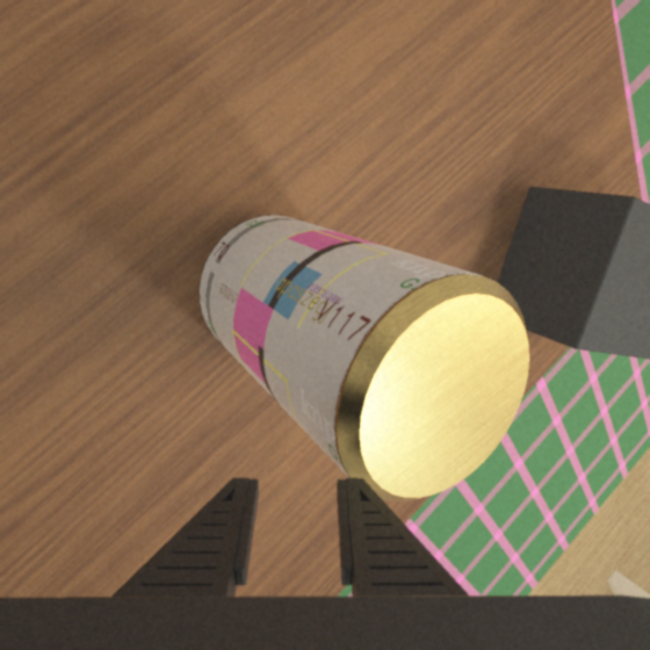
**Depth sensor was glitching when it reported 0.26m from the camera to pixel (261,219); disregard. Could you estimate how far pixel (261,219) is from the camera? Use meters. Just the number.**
0.204

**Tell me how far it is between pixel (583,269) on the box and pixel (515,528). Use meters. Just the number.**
0.26

